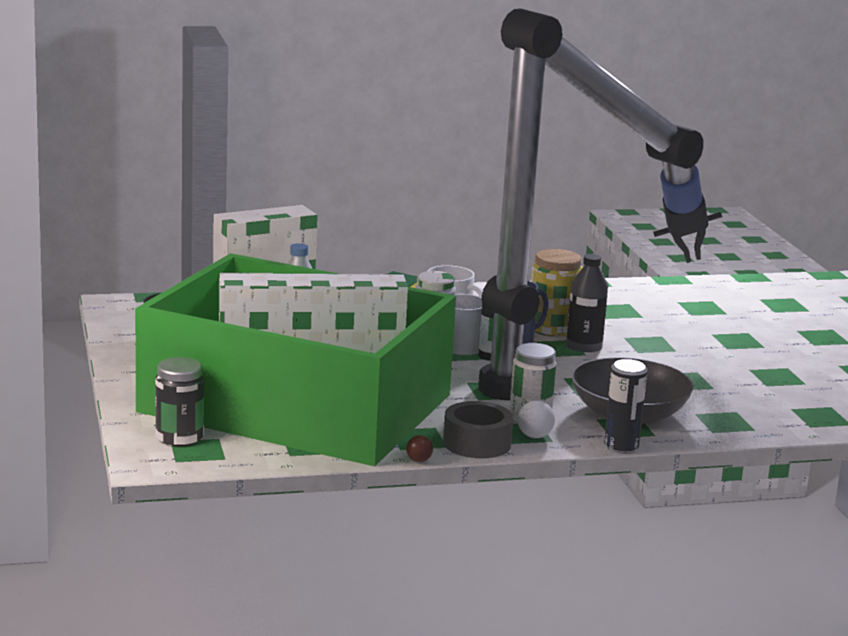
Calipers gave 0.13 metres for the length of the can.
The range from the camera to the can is 2.37 metres.
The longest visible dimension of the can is 0.13 metres.
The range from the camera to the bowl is 2.57 metres.
